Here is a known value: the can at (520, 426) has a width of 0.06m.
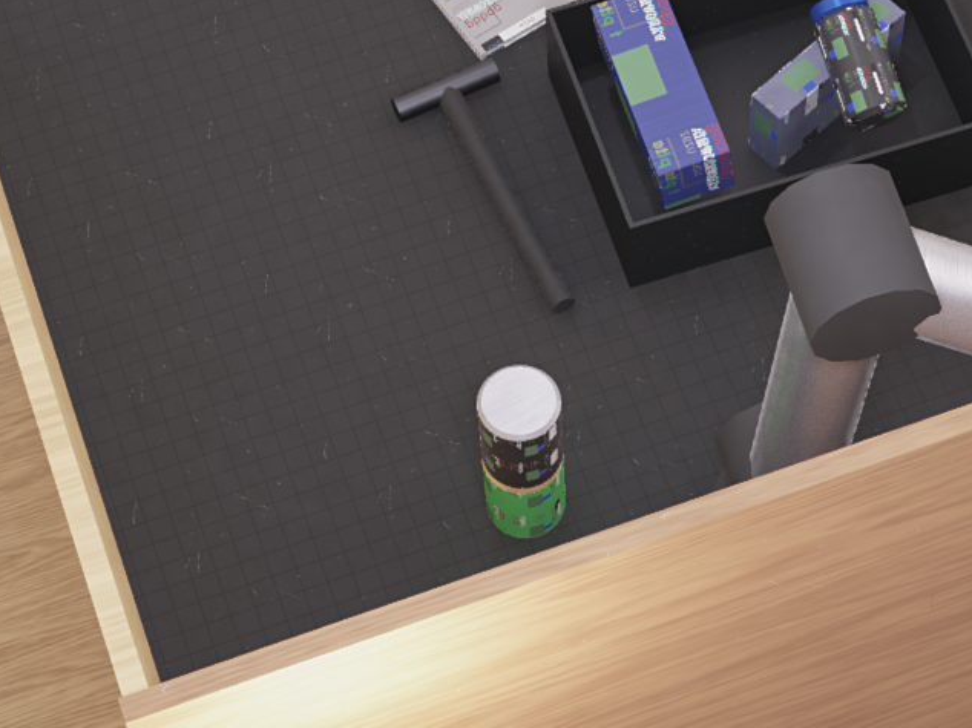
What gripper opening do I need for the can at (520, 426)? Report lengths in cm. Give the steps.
Actual size = 6.0 cm (as stated)
Answer: 6.0 cm
